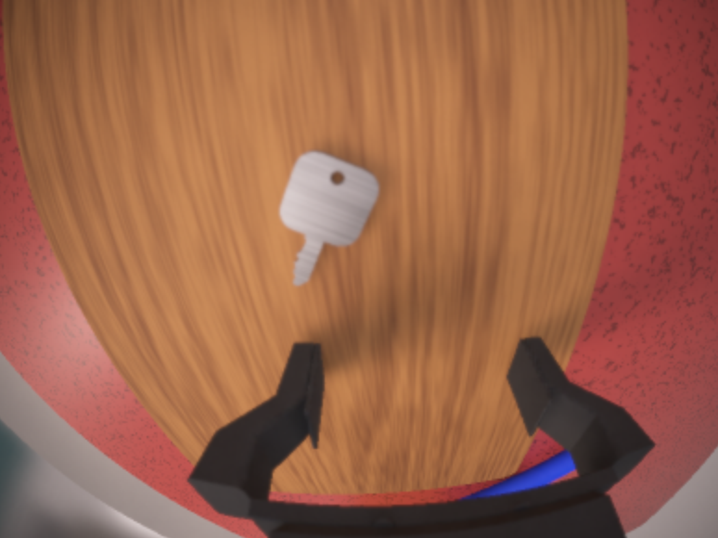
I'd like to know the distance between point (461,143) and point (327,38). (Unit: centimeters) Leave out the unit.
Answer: 4.5
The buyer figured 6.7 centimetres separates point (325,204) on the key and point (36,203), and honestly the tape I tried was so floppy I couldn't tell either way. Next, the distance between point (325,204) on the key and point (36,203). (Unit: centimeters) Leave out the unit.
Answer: 12.4
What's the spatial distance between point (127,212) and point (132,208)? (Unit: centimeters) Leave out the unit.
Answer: 0.3
